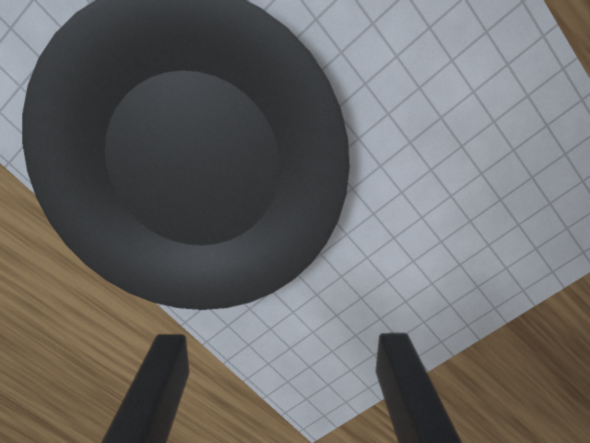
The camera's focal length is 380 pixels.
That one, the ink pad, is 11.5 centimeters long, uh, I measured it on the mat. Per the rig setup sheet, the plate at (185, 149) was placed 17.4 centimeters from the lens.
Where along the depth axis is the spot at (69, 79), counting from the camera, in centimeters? about 15.9 cm
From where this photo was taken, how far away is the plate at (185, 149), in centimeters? 17.4 cm
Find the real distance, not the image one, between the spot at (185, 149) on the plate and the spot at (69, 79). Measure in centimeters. about 5.3 cm
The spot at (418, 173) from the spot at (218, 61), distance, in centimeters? about 10.2 cm
